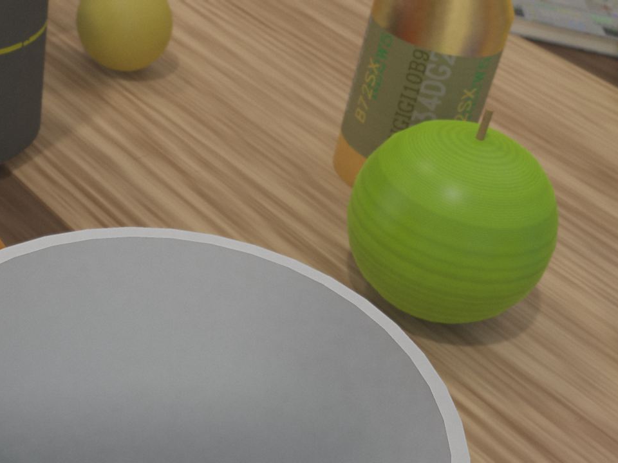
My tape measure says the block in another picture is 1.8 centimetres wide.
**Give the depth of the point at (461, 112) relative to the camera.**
It's 36.1 centimetres away.

